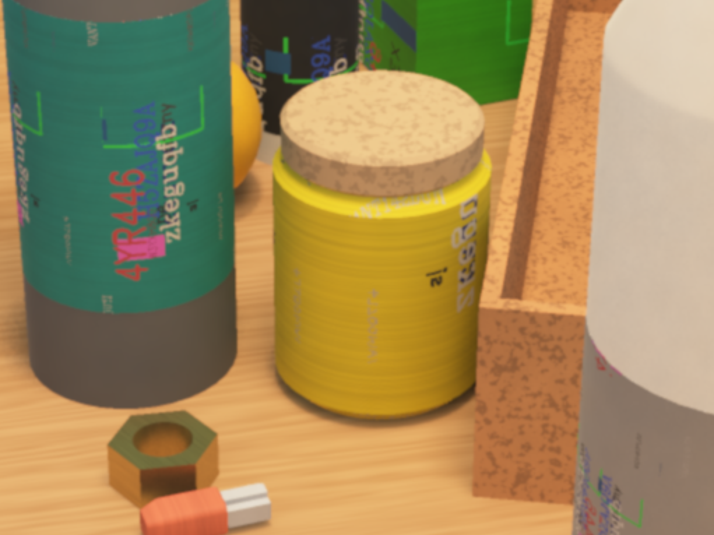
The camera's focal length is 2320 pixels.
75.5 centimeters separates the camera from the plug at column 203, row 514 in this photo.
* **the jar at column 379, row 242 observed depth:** 77.7 centimeters.
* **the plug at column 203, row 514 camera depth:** 75.5 centimeters.
